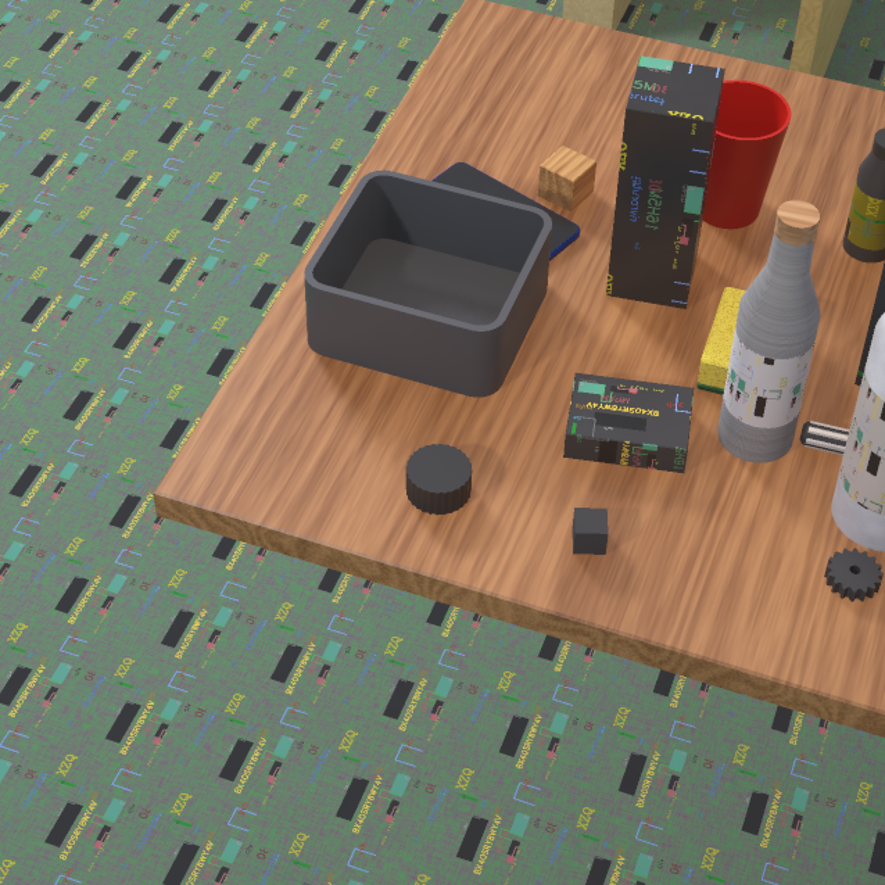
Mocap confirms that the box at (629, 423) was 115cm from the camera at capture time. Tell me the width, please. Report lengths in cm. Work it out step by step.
Distance from the camera = 115.0 cm (as stated)
Edge pixels: (569, 415), (689, 430)
Span in pixels = √((689 - 569)² + (430 - 415)²) = 121 px
Focal length ≈ 1900 px
Physical span = distance from the camera · span in pixels / focal length = 115.0 · 121 / 1900 = 7.3 cm
